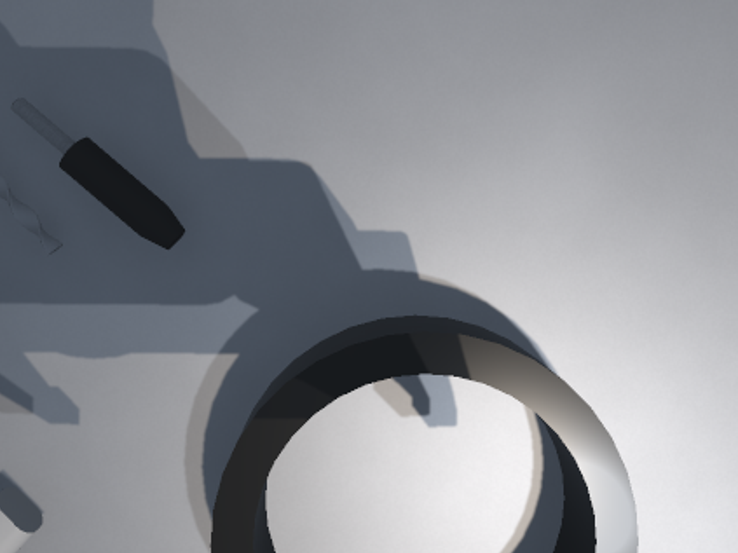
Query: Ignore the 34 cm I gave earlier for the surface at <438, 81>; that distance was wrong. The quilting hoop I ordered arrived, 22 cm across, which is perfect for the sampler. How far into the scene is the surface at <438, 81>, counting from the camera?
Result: 17.6 cm
